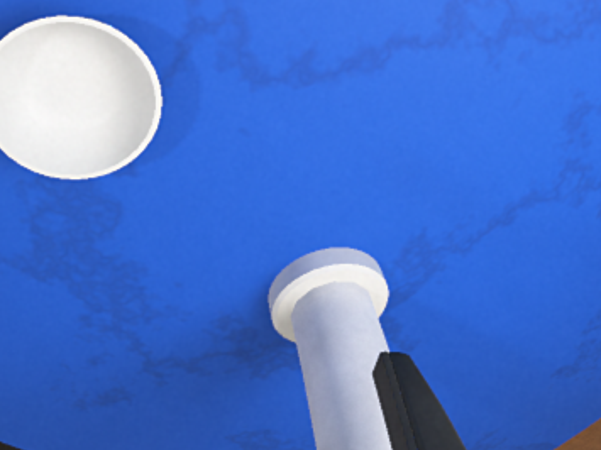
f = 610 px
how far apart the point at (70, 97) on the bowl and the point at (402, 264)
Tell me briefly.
approx 275 mm
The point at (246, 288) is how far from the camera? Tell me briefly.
It's 451 mm away.
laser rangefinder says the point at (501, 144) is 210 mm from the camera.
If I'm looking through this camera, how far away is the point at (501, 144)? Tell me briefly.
That's given as 210 mm.
